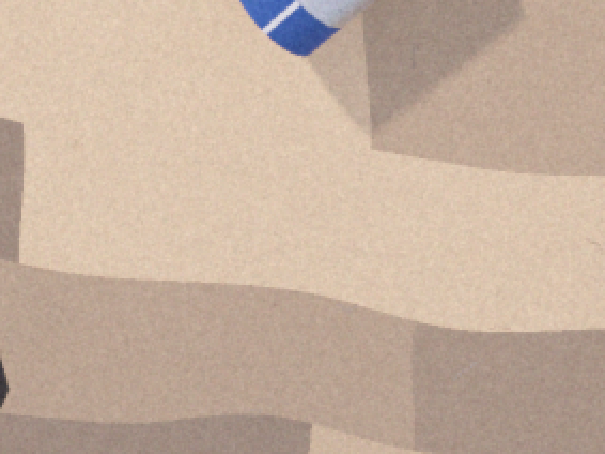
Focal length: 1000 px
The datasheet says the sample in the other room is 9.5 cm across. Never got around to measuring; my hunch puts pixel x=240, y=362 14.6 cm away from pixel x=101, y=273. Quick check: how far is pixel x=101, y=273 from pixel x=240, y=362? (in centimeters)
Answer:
approx 5.2 cm
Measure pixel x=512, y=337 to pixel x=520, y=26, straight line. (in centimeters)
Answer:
Somewhere around 10.5 cm.
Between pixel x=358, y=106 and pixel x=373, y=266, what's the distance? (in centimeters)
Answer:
About 5.4 cm apart.
